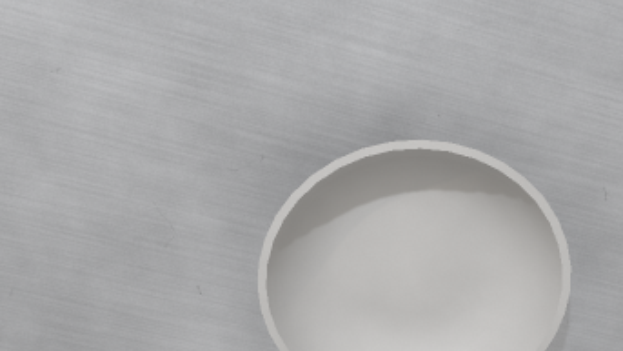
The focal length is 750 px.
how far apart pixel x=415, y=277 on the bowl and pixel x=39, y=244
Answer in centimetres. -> Roughly 14 cm.
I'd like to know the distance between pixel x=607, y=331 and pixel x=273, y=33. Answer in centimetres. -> Roughly 17 cm.
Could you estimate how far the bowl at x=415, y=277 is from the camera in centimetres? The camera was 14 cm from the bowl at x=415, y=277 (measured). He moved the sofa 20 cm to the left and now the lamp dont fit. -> 14 cm.
